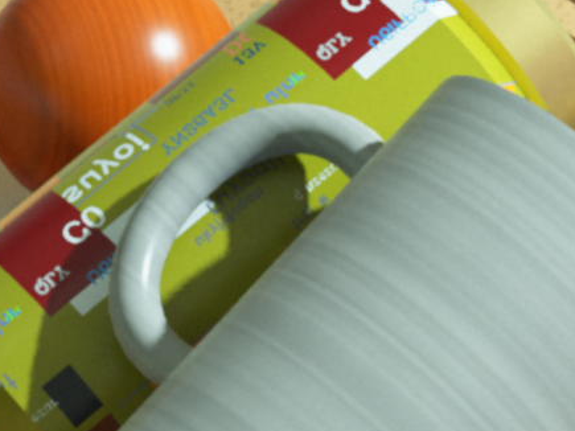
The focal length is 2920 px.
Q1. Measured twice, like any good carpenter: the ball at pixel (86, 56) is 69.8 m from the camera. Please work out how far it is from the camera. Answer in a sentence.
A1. I think there's been a mix-up: it looks like 69.8cm, not 69.8 m.

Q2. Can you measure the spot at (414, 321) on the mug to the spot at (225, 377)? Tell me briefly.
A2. ~3.5cm

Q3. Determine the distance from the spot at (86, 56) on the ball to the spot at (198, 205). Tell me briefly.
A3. It's about 13.4cm.

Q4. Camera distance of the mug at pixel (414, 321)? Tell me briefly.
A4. 50.6cm.

